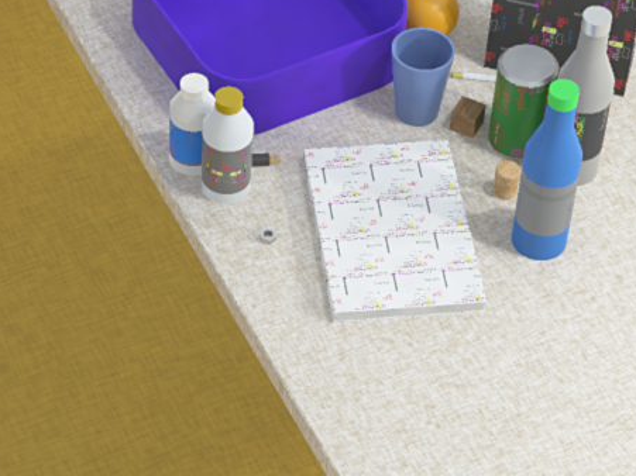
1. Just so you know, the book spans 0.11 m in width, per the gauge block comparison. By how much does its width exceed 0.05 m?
0.06 m
